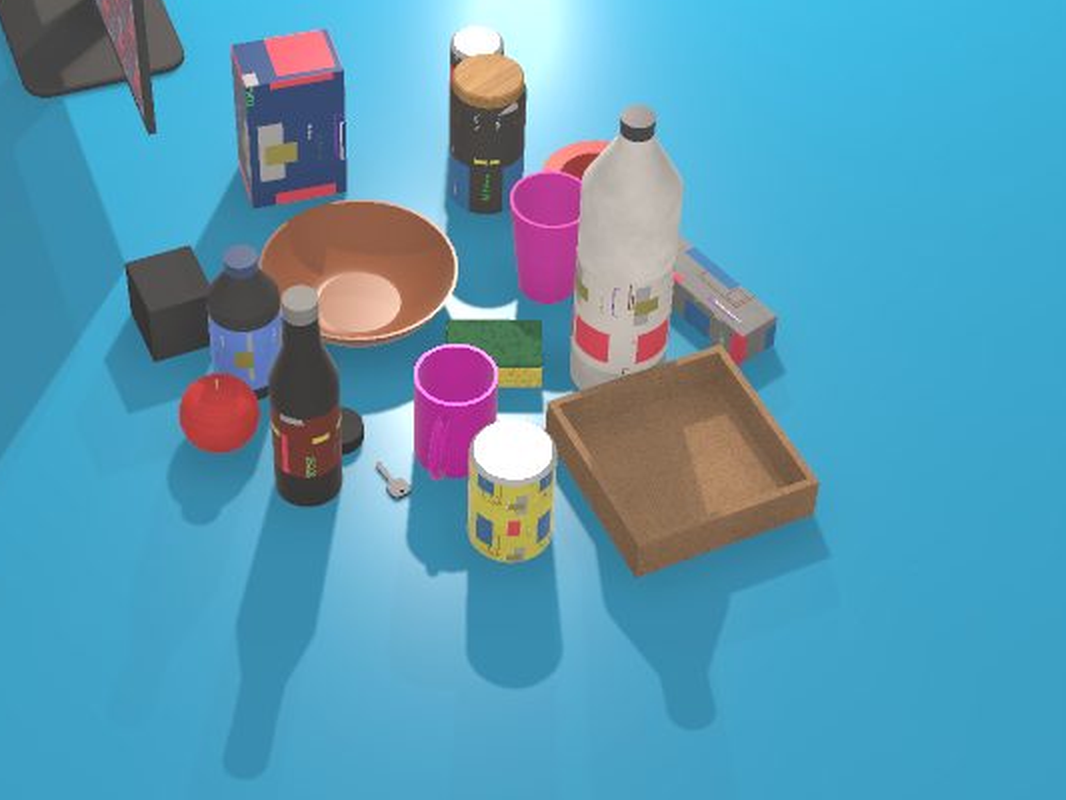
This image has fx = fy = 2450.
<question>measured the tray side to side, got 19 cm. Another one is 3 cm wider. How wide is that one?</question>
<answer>22 cm</answer>
